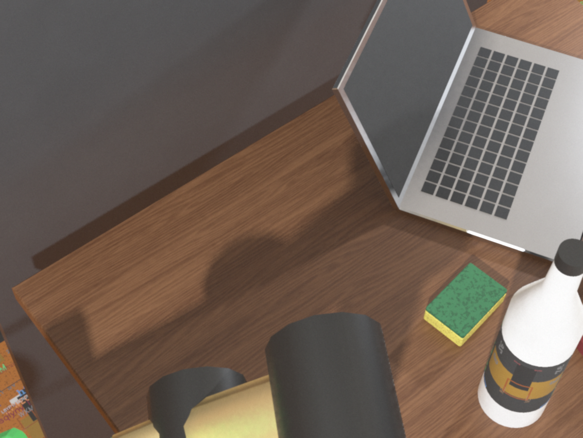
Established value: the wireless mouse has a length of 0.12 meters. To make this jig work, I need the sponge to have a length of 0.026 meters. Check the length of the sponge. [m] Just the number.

0.089

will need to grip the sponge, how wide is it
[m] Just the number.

0.059

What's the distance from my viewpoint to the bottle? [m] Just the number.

1.057

